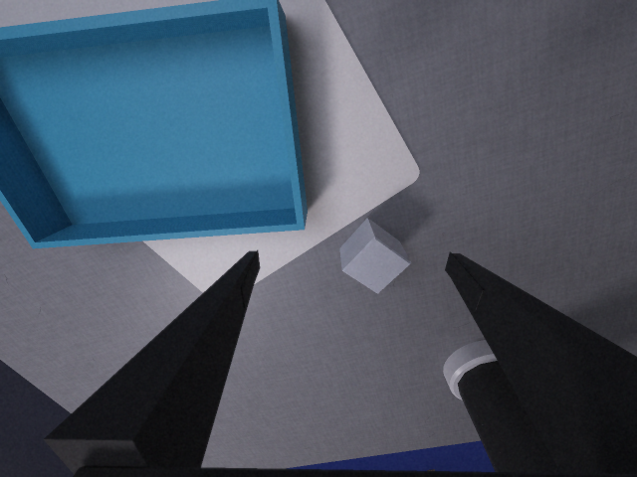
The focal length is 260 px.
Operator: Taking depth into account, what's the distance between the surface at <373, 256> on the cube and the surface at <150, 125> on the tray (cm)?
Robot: 20 cm.
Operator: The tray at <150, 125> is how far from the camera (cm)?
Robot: 20 cm.
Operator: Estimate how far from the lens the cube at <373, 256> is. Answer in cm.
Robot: 20 cm.
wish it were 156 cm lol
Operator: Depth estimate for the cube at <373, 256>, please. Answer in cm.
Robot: 20 cm.
